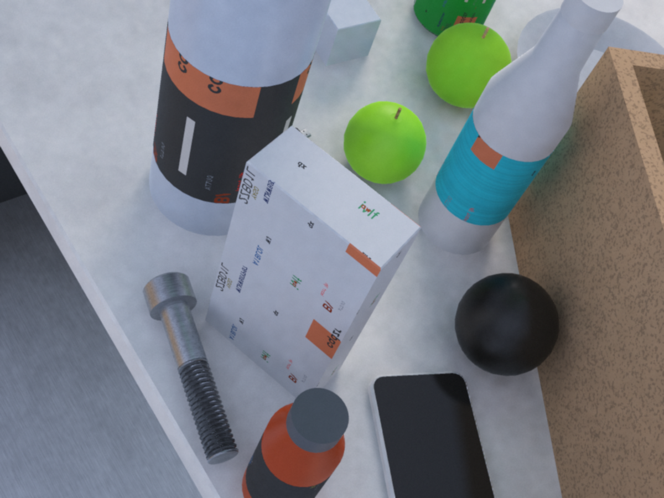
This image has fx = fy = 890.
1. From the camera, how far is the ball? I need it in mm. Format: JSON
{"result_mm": 573}
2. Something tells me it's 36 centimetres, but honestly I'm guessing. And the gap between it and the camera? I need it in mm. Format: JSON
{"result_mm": 573}
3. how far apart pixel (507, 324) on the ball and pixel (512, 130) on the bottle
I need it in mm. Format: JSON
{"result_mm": 123}
